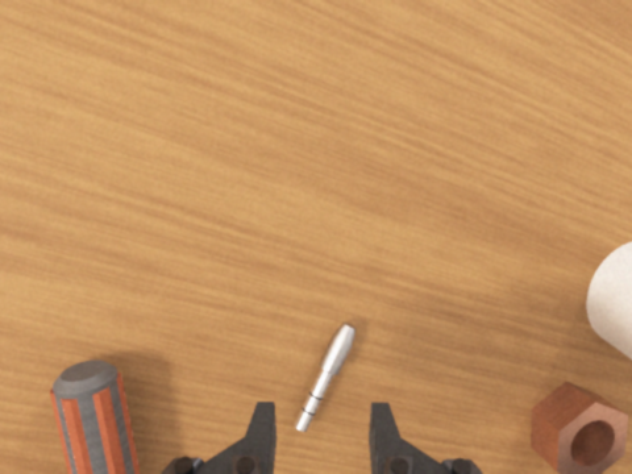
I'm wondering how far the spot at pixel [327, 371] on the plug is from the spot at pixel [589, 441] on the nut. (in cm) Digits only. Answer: 14.8
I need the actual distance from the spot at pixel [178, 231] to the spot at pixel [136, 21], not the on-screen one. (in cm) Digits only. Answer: 7.5
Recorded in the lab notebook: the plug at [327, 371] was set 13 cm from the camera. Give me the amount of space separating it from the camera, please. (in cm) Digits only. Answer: 13
